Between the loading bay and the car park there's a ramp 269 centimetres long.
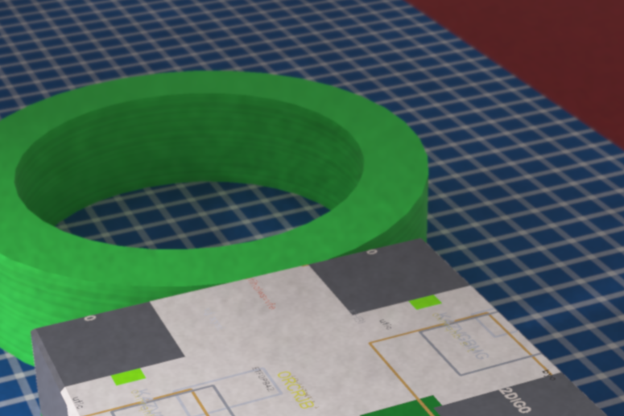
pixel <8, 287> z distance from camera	28 centimetres
